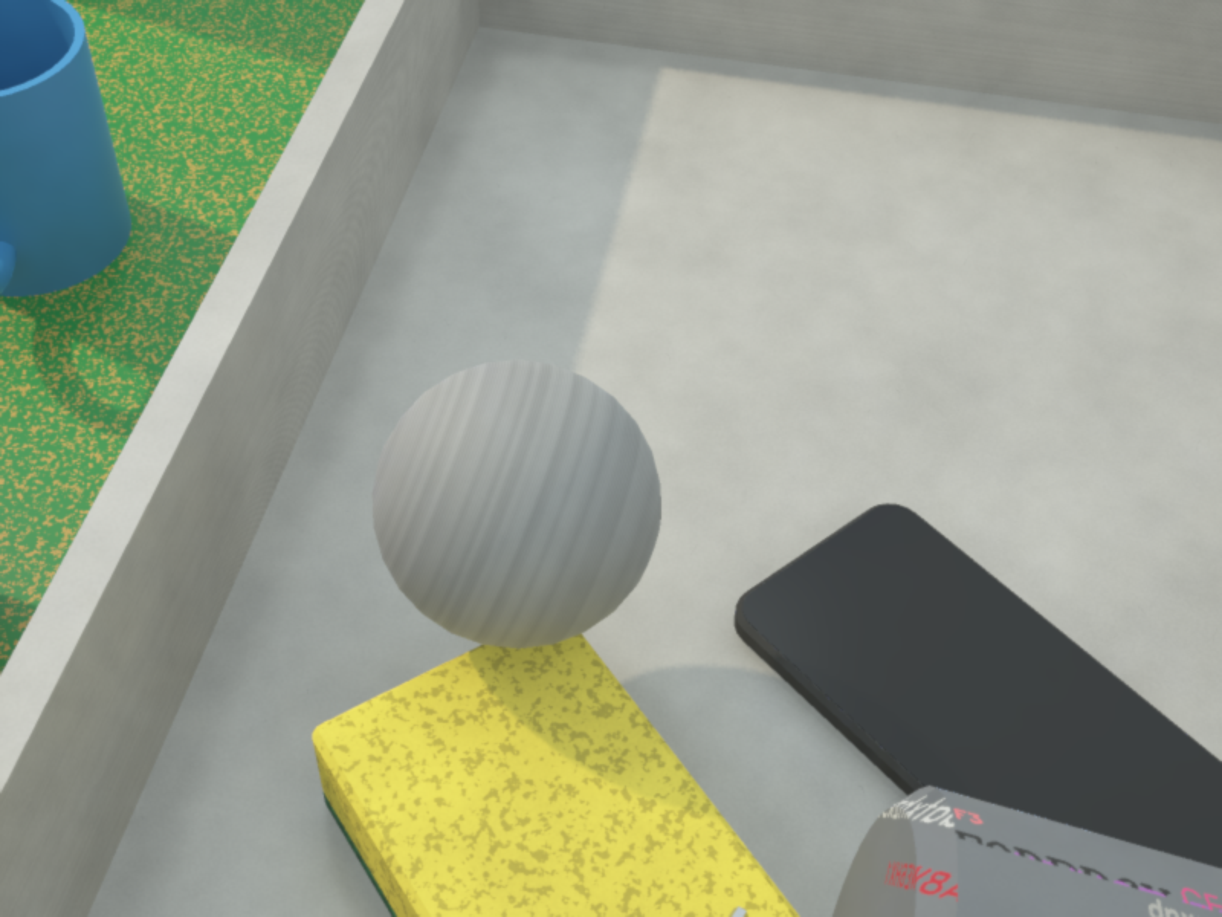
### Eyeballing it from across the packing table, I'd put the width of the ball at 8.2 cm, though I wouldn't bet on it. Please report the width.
7 cm.

